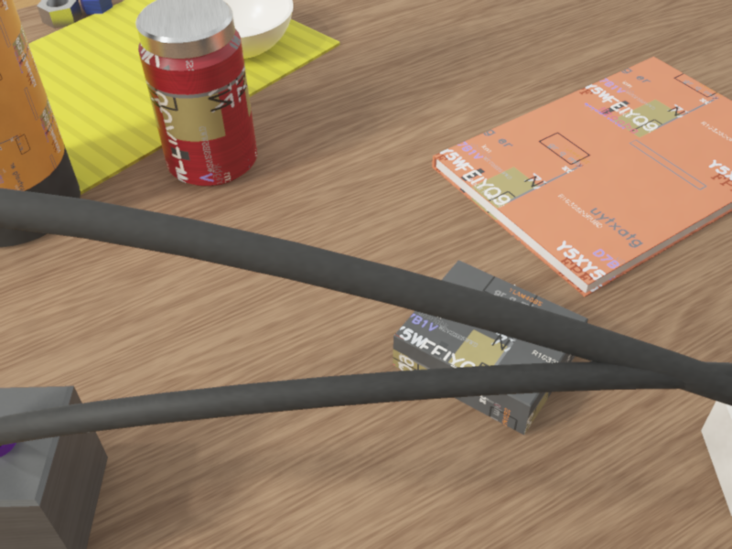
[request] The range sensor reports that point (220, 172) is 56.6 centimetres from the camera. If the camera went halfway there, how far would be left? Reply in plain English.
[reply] That would be 28.3 centimetres.
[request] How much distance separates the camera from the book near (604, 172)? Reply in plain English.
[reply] It's 56.4 centimetres away.
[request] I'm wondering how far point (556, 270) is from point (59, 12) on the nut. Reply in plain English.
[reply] 51.4 centimetres
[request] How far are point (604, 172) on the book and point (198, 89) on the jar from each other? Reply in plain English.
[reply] I get 28.3 centimetres.
